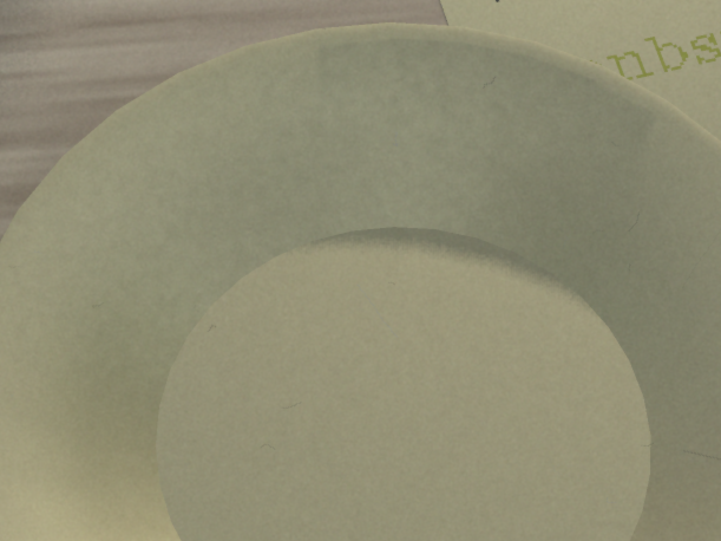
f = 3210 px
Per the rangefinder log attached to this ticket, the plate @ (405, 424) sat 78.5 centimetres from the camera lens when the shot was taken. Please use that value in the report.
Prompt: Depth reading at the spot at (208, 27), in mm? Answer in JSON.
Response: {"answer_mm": 850}

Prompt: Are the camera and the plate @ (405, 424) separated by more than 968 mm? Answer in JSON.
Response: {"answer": false}

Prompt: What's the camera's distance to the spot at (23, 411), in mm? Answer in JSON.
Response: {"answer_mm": 766}

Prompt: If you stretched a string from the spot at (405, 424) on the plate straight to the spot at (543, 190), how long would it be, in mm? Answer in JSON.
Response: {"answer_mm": 72}

